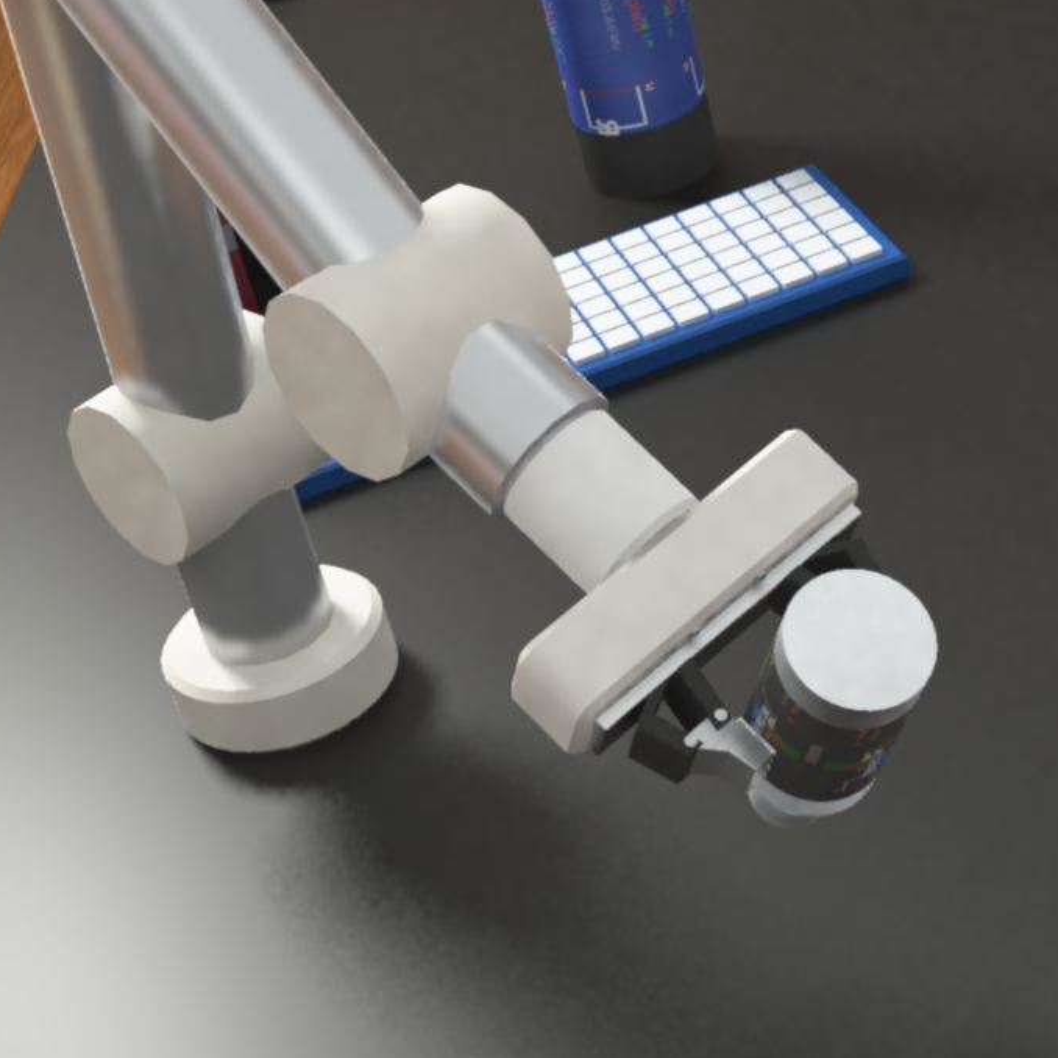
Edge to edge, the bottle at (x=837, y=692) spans 0.051 m.
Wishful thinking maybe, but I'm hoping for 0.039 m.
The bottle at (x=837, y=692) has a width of 0.051 m.
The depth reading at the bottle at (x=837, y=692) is 1.042 m.
